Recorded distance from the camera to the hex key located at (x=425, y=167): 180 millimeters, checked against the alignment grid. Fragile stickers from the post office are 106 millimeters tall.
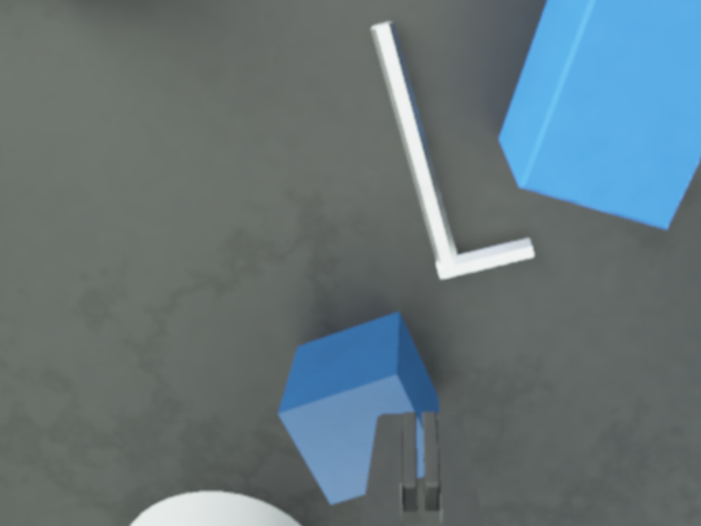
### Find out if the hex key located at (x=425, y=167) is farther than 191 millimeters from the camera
No.

